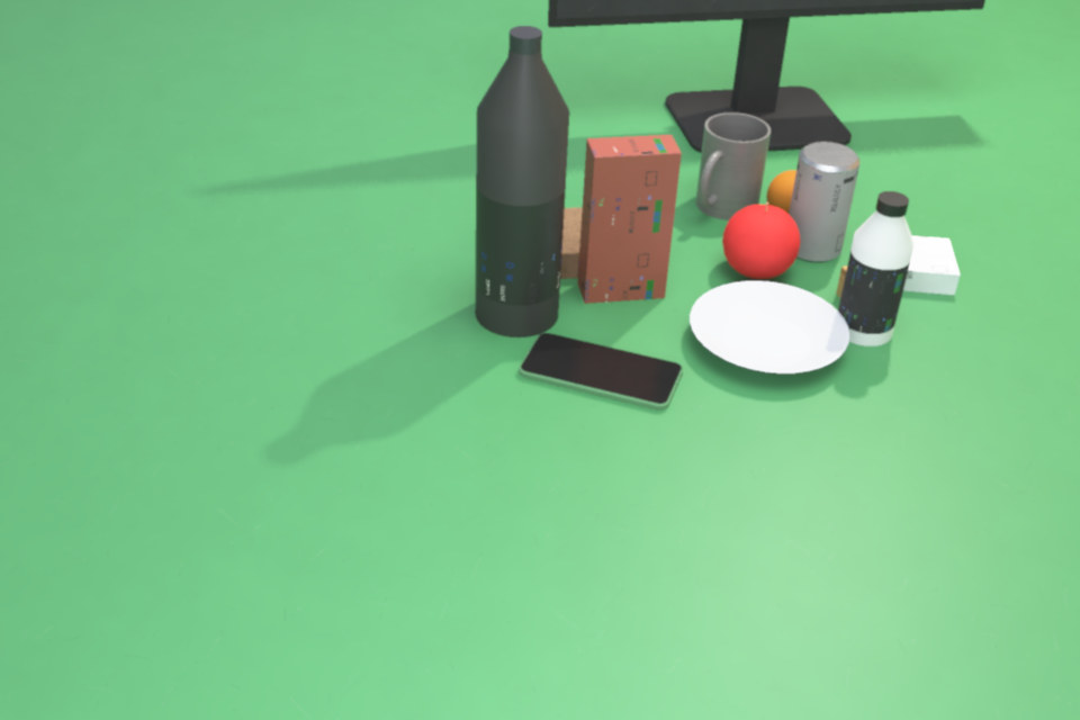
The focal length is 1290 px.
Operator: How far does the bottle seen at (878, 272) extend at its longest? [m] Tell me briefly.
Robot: Estimated 0.16 m.
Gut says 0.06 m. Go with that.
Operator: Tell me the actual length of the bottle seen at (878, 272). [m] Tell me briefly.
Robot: About 0.16 m.
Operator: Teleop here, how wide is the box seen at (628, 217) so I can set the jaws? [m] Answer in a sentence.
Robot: I'd put it at 0.1 m.
